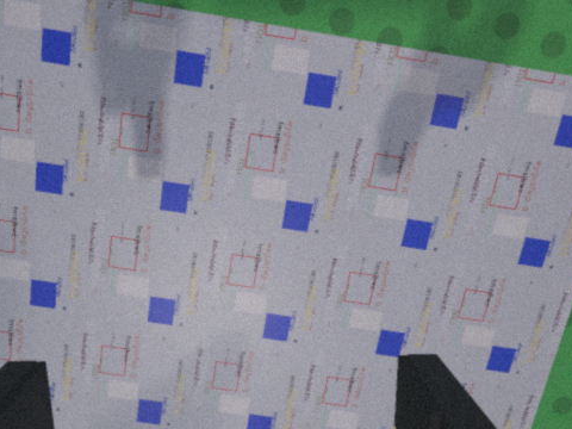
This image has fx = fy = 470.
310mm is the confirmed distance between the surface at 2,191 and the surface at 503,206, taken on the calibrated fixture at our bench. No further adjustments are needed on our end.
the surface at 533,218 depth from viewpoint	300mm
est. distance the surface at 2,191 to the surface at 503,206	310mm
